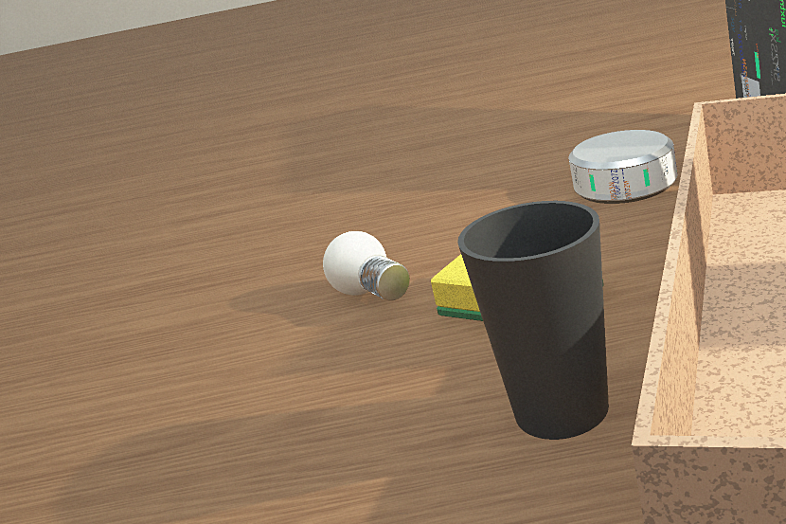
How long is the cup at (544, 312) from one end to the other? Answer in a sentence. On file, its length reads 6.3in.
The longest visible dimension of the cup at (544, 312) is 6.3in.
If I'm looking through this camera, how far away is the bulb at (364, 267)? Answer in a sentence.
The z-distance from the camera to the bulb at (364, 267) is 32.8in.
